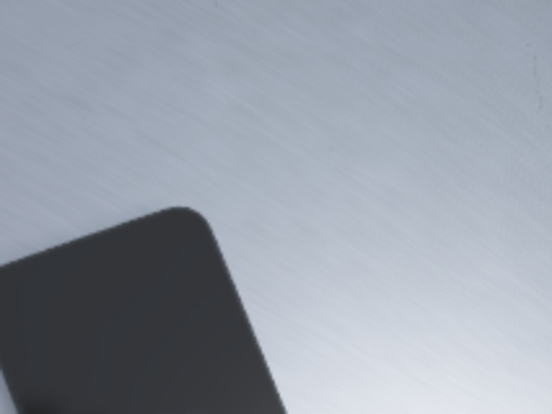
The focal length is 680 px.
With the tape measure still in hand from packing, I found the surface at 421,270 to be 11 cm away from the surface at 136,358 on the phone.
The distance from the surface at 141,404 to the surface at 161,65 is 12 cm.
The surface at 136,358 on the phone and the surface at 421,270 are 11 cm apart.
